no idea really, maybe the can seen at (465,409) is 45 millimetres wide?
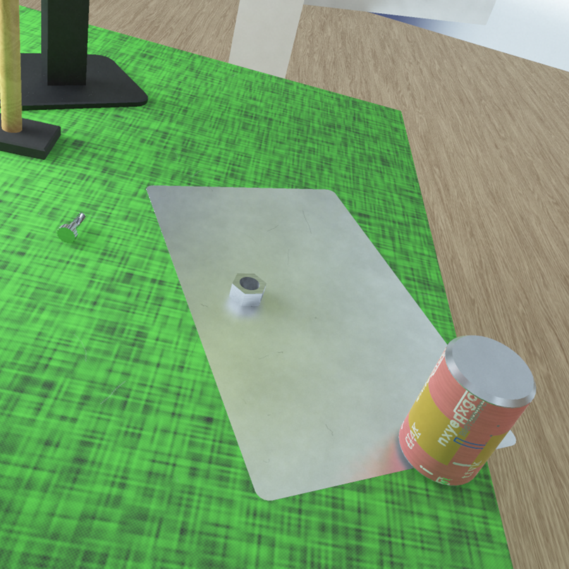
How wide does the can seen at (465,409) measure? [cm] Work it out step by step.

Depth ≈ 47.0 cm
Edges: (426, 382), (502, 439)
Size in pixels = sqrt((502 - 426)^2 + (439 - 382)^2) = 95 px
Focal length ≈ 600 px
Real size = depth * size in pixels / focal length = 47.0 * 95 / 600 = 7.4 cm
